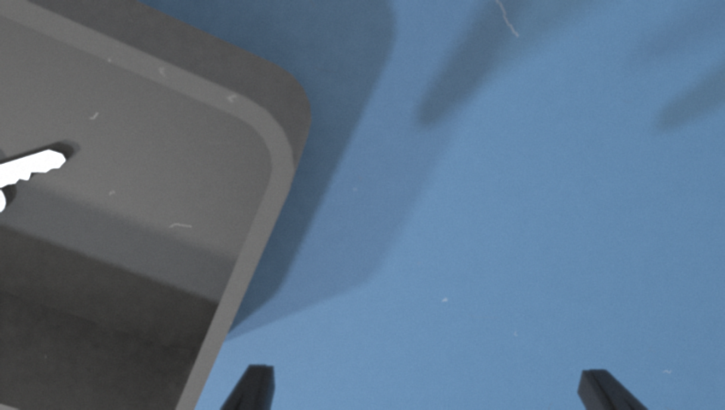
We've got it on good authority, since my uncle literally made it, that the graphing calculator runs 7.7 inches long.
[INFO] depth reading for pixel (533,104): 5.8 inches.
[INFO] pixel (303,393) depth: 7.6 inches.
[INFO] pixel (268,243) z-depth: 6.6 inches.
